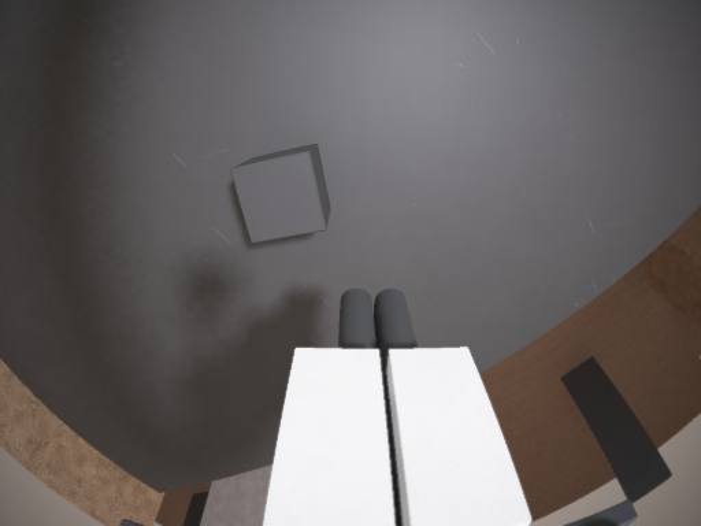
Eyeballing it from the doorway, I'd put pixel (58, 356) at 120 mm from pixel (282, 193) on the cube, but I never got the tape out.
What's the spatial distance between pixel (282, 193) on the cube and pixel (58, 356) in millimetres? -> 468
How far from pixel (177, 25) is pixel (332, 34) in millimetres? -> 128
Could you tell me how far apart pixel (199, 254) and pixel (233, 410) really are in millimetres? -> 216
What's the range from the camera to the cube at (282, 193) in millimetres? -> 208
